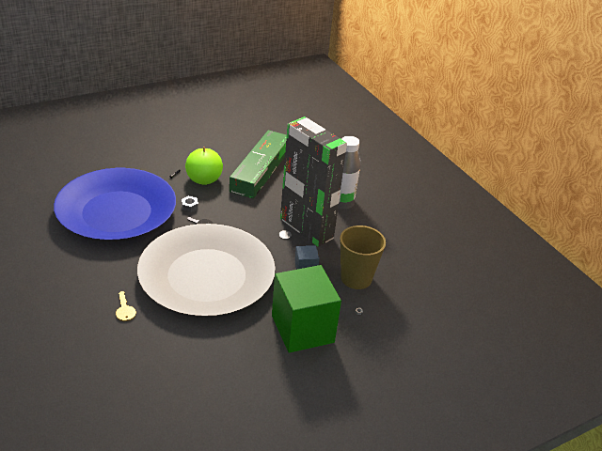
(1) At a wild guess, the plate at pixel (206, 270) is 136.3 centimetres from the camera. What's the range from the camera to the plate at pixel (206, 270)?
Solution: 113.1 centimetres
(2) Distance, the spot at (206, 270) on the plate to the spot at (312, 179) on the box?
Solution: 21.6 centimetres
